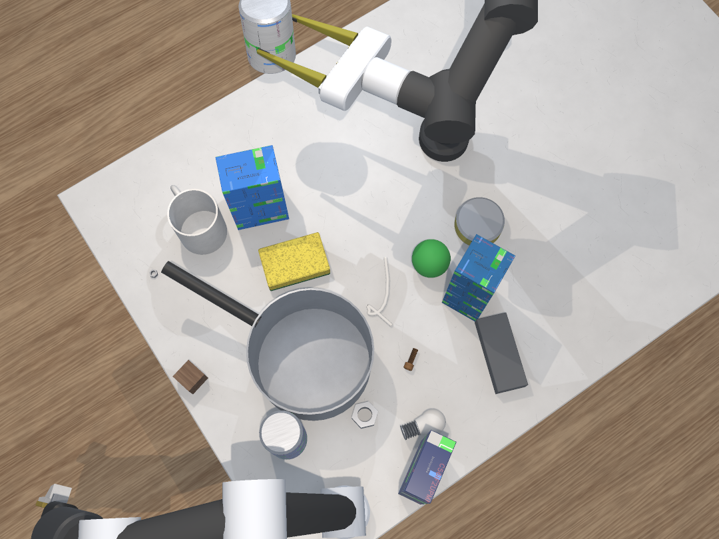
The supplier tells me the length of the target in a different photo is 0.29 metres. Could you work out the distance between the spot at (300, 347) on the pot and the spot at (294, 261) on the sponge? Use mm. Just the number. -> 148
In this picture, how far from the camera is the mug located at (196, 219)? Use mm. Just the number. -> 1423
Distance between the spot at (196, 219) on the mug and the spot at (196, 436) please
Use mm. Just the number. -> 808
